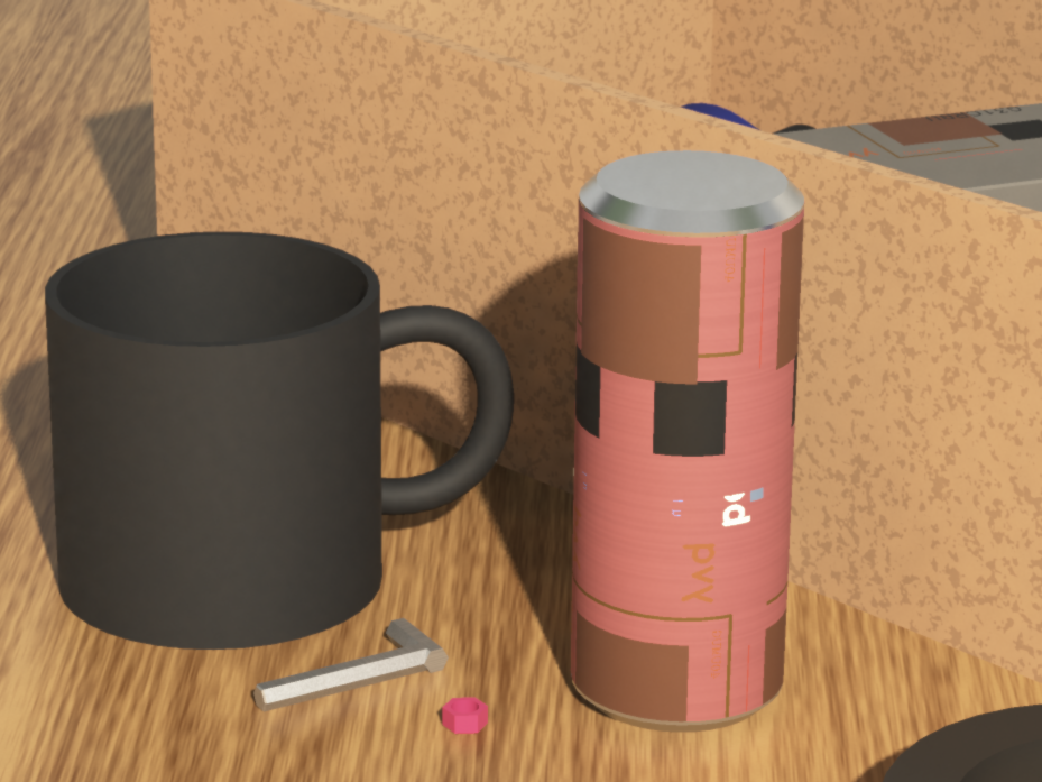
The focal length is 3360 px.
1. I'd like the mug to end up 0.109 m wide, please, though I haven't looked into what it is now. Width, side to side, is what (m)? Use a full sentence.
Measured across, the mug comes to 0.122 m.
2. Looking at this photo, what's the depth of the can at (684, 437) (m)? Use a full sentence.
In camera coordinates, the can at (684, 437) has a depth of 0.785 m.
